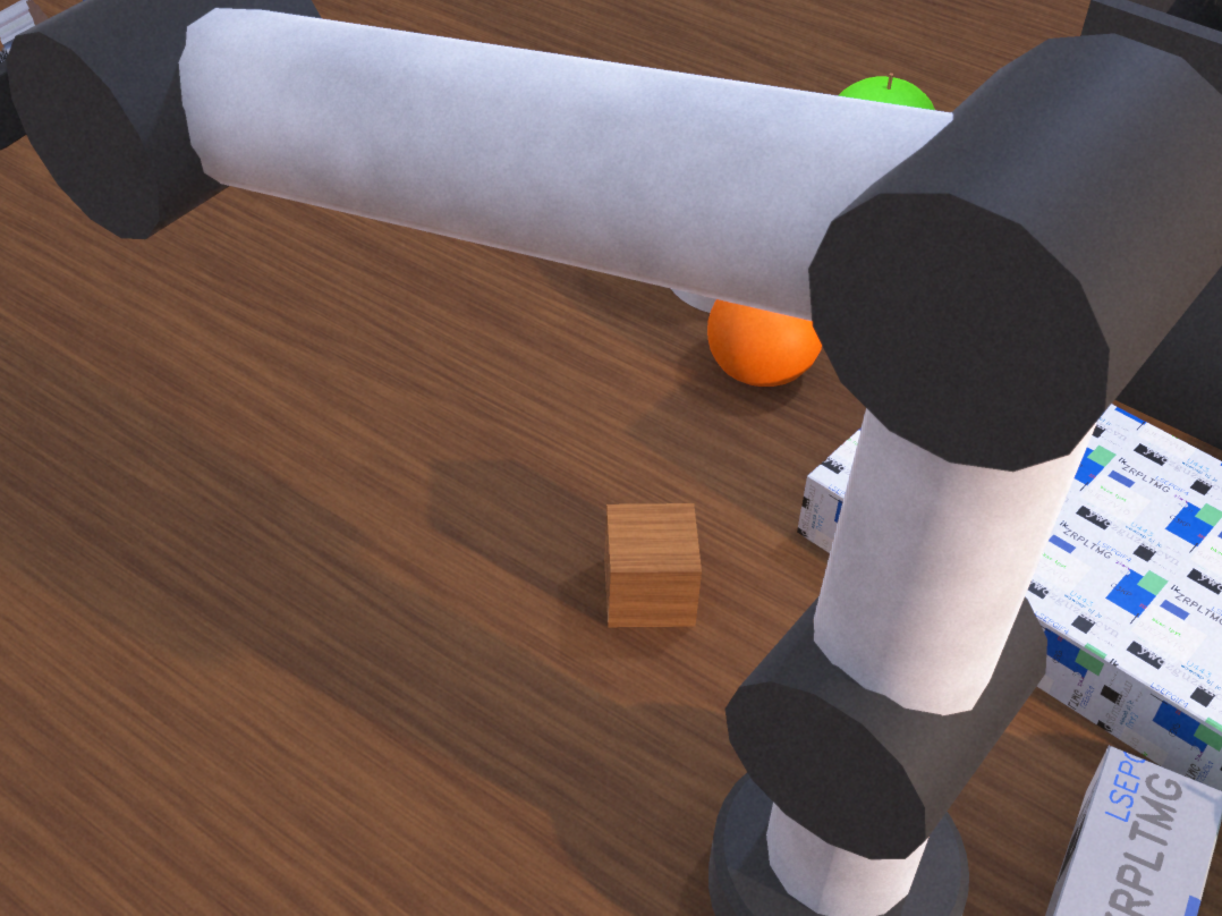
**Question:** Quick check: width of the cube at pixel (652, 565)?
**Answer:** I'd put it at 0.045 m.

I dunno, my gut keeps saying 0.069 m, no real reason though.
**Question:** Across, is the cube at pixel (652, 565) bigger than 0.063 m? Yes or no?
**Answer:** no

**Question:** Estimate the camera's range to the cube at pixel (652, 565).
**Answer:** 0.702 m or so.

